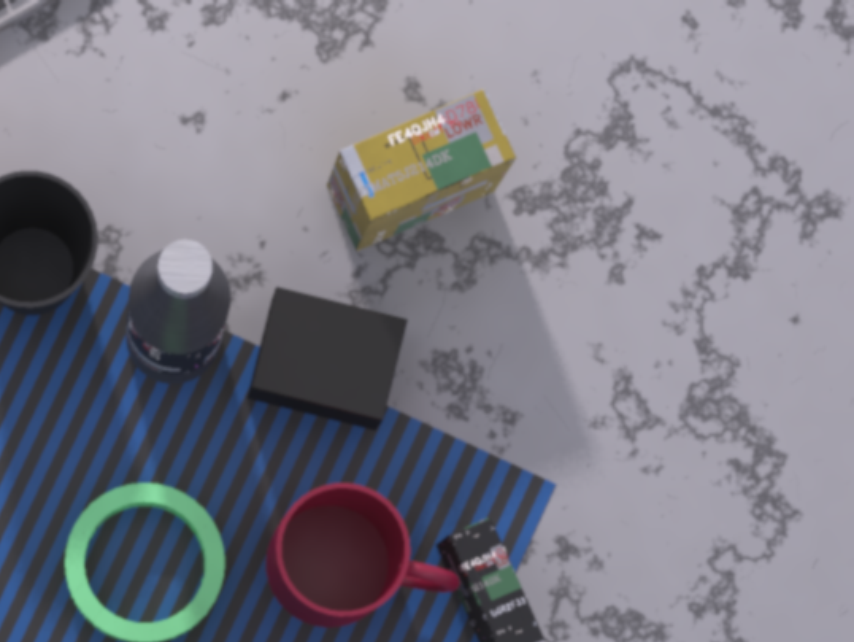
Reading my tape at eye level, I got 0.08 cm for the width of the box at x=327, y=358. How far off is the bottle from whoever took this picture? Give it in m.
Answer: 1.6 m
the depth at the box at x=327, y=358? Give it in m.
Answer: 1.72 m
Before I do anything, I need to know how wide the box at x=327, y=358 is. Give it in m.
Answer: That 0.08 cm doesn't fit this picture. I'd estimate 0.08 m.
